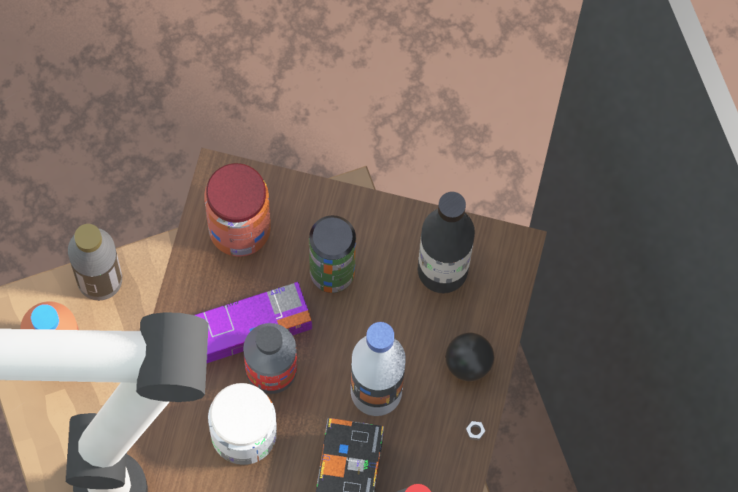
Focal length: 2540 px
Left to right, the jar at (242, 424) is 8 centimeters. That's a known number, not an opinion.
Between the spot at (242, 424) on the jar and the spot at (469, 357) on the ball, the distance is 29 centimeters.
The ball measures 6 centimeters across.
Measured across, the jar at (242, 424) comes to 8 centimeters.
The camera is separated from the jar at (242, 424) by 303 centimeters.
